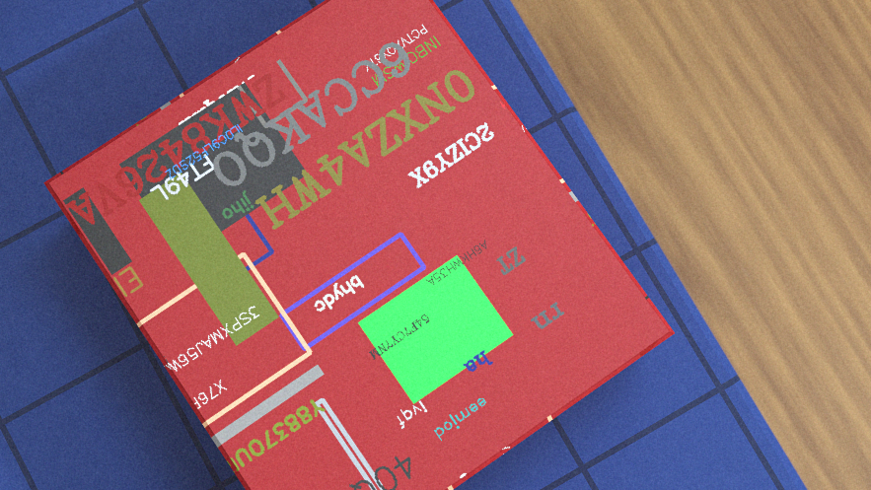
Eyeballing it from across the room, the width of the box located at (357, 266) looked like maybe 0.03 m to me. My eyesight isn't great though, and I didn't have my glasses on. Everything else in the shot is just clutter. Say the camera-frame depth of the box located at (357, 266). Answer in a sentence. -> The depth of the box located at (357, 266) is 0.24 m.
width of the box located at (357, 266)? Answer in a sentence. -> The width across the box located at (357, 266) works out to 0.07 m.
